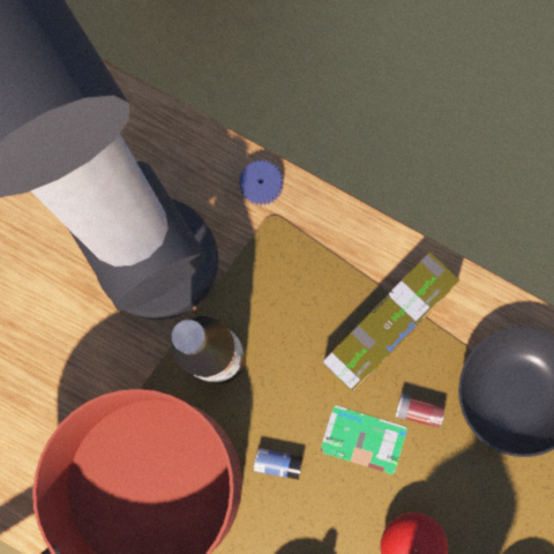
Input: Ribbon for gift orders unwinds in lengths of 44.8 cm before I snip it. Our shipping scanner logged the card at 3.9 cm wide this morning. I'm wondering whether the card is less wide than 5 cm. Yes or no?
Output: yes
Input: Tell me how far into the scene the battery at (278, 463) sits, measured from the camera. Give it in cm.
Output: ~86.3 cm
